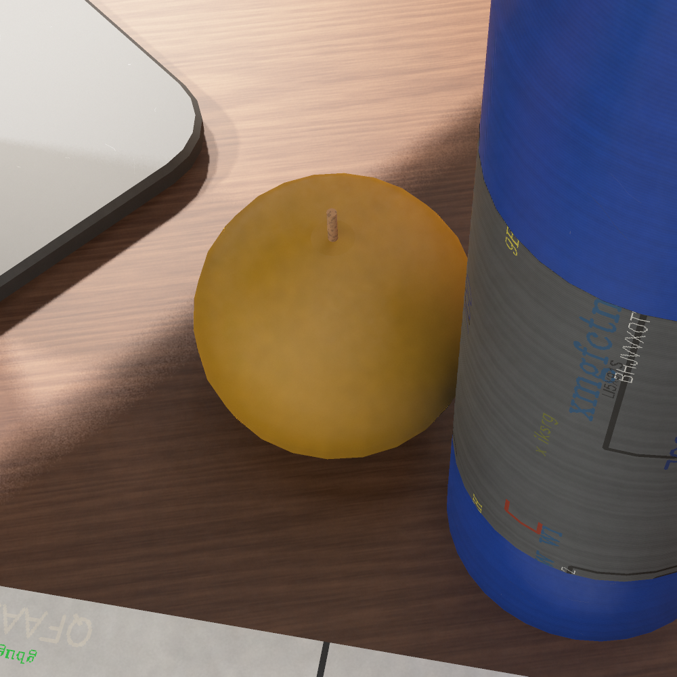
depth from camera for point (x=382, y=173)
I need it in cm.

44

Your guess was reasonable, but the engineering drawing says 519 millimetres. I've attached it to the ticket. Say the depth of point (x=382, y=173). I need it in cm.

51.9

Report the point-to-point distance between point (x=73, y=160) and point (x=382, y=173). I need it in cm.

11.5

